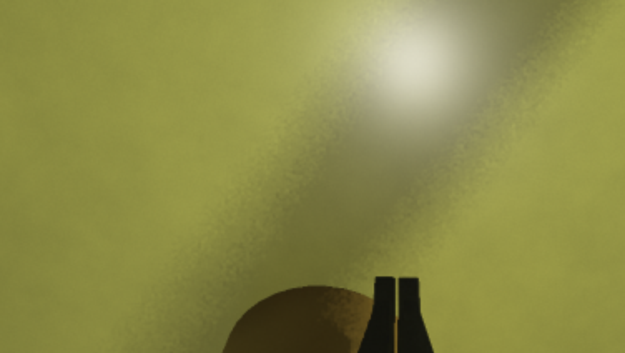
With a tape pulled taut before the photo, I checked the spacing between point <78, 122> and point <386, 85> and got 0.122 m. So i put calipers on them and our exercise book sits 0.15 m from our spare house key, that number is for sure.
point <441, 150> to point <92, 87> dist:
0.137 m
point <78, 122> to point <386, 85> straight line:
0.122 m
